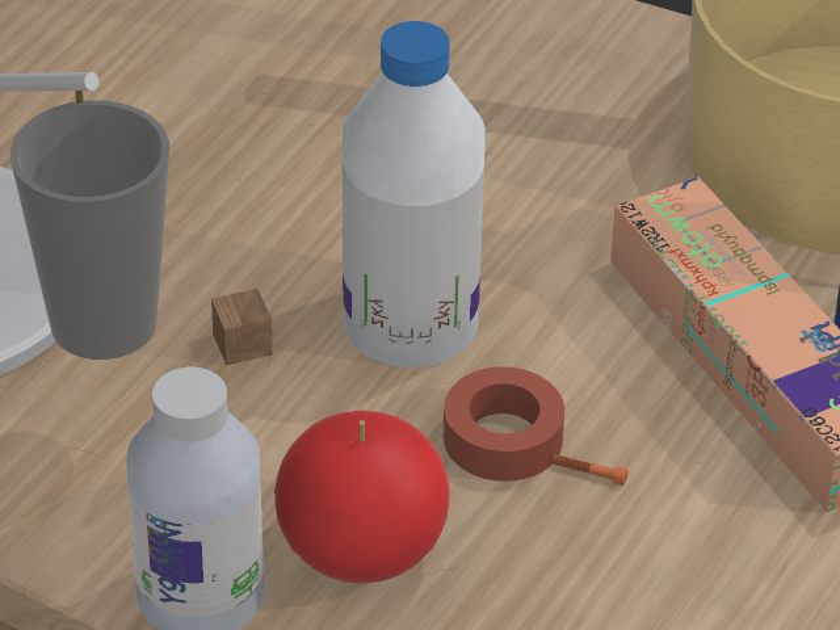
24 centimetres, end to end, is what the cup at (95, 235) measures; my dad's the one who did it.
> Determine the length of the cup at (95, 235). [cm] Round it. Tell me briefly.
Using the given value, 24 centimetres.
